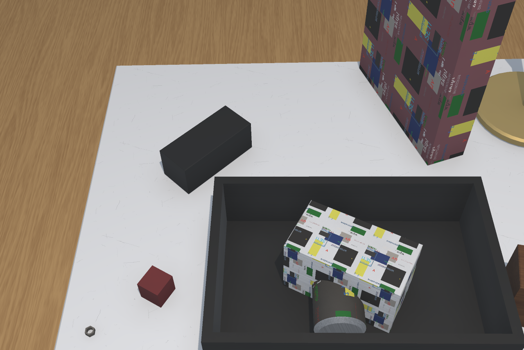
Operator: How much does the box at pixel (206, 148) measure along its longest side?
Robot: Around 4.8 inches long.
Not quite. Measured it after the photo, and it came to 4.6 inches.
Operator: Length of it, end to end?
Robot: 4.6 inches end to end.
